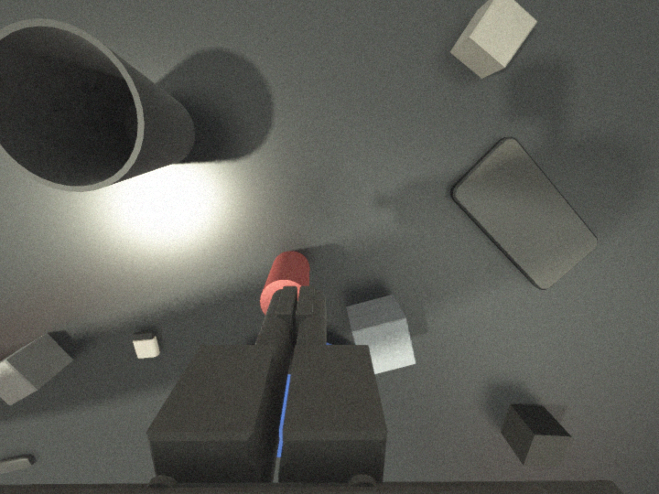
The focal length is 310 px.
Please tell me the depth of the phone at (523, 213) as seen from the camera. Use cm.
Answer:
Approximately 27.8 cm.
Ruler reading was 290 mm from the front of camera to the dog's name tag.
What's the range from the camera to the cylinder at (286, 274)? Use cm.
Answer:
Approximately 22.6 cm.
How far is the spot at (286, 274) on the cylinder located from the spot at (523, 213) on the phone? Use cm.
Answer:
Approximately 22 cm.
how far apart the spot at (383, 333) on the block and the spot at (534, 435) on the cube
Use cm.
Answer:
Approximately 20.6 cm.
